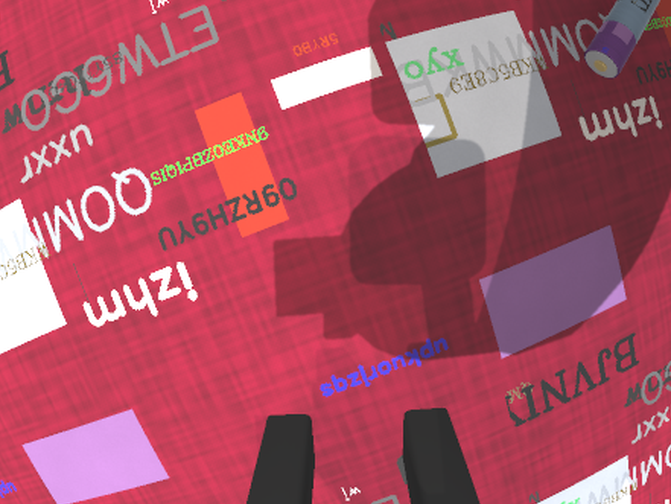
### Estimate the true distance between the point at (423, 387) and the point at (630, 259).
9.2 cm

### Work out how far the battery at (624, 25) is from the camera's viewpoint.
13.3 cm

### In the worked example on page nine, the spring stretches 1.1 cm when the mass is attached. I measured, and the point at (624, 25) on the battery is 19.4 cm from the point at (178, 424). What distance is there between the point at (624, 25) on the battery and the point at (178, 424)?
19.4 cm

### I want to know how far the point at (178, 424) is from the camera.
14 cm

